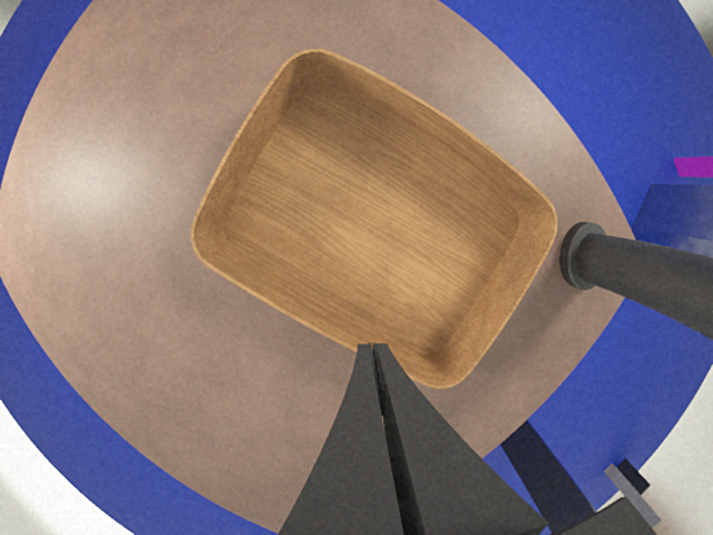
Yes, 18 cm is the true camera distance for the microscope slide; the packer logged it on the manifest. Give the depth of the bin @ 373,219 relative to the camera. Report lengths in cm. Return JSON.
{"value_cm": 28.8}
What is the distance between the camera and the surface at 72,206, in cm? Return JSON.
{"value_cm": 27.1}
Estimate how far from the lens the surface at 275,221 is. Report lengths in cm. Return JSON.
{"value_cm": 28.5}
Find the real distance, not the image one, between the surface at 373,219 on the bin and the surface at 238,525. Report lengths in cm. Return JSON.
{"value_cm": 243.5}
